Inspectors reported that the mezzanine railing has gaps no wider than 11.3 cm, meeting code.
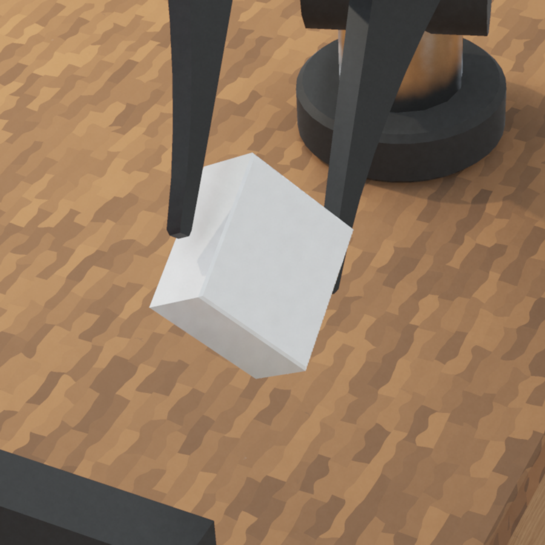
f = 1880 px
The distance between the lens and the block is 57.5 cm.
